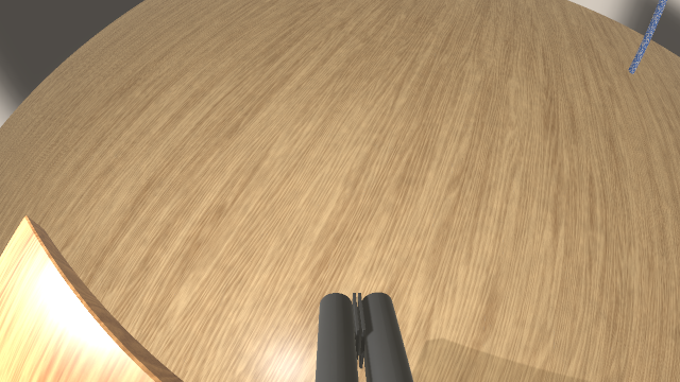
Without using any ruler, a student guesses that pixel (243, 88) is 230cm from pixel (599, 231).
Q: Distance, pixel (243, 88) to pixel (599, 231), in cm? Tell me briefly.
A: Measured in 3D, the distance from pixel (243, 88) to pixel (599, 231) is 192.2cm.
